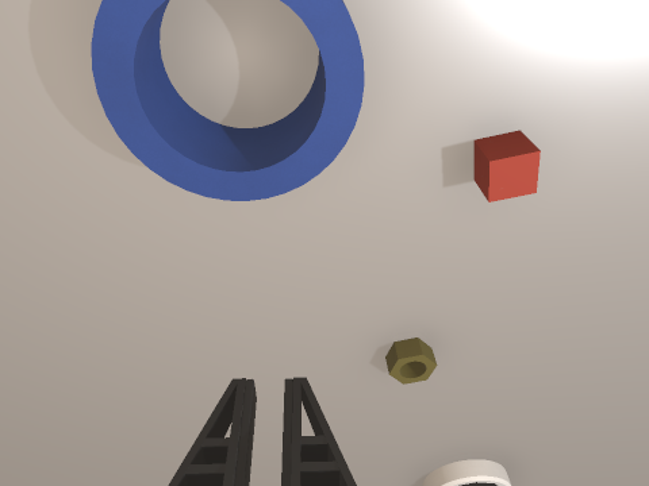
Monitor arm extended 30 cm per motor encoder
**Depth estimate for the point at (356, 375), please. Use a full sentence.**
The camera sees the point at (356, 375) at a depth of 38.4 cm.

